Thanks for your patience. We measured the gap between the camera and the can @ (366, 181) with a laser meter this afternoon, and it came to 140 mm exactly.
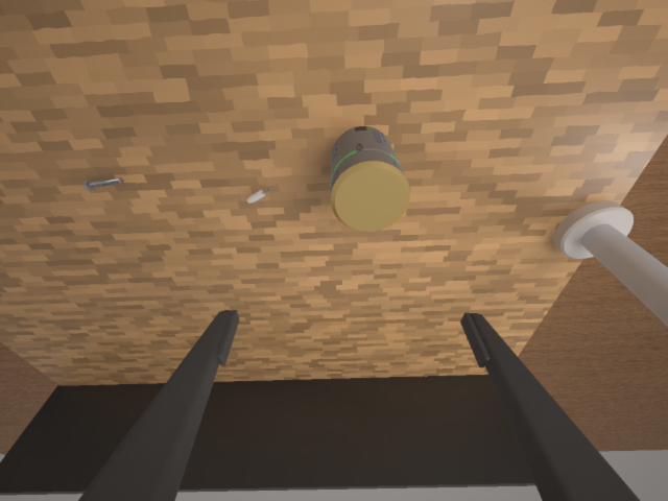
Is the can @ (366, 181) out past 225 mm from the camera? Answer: no
